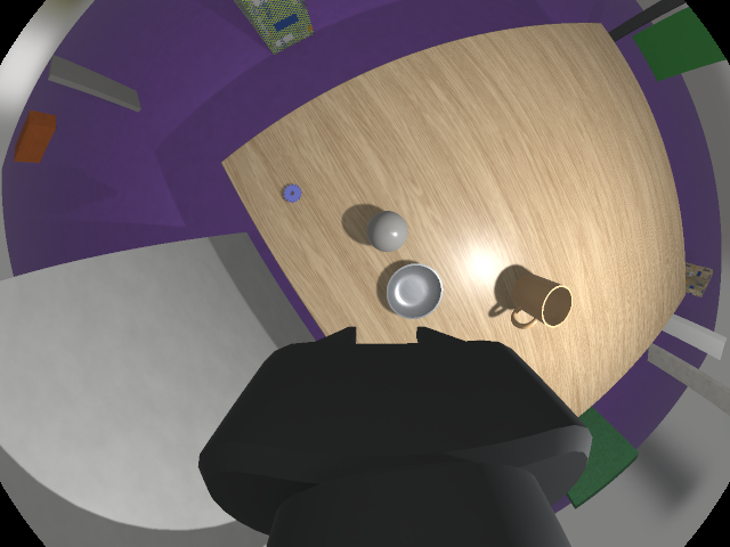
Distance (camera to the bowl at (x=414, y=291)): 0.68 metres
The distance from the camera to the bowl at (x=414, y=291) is 0.68 metres.
